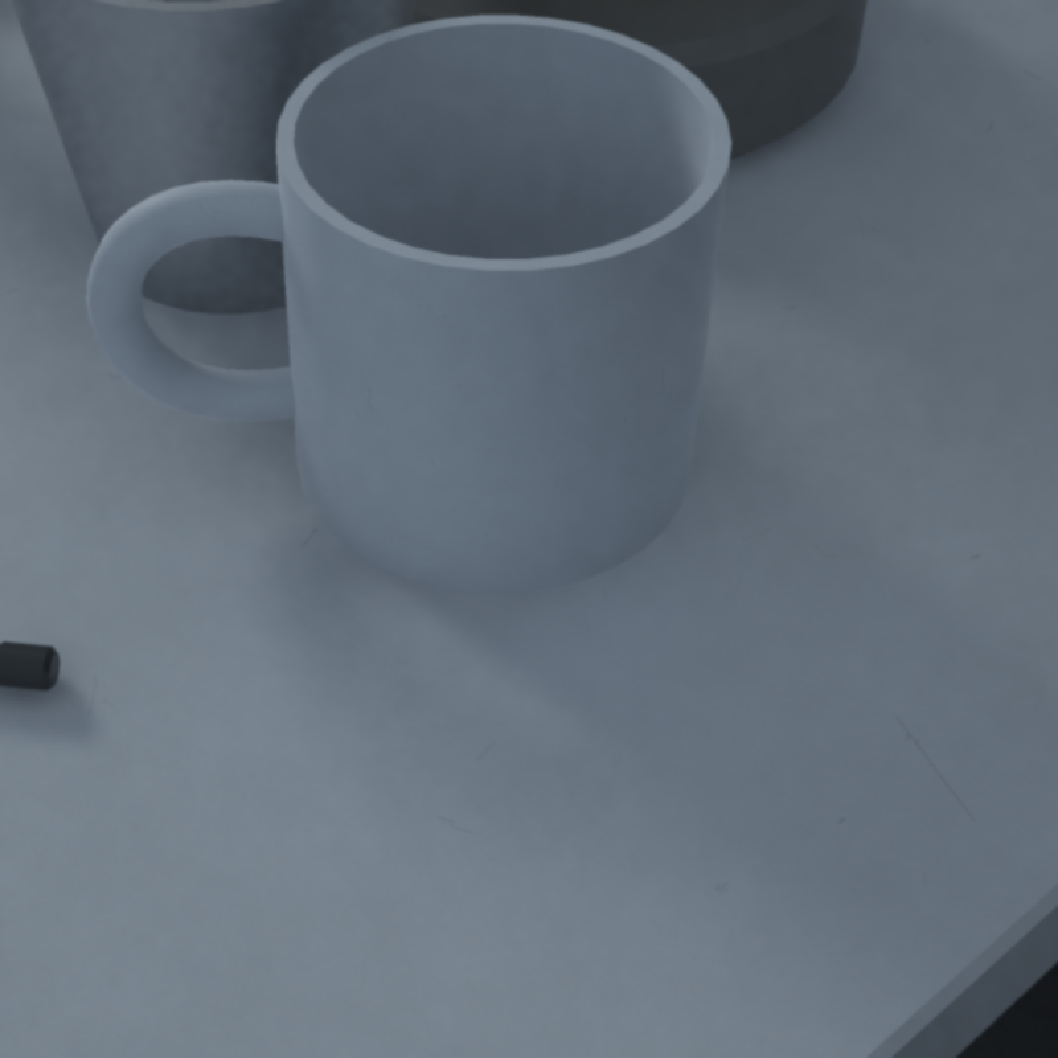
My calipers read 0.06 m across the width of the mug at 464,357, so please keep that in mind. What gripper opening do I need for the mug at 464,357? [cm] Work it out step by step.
True size = 6.0 cm (as stated)
There's nothing to calculate: the width is 6.0 cm.
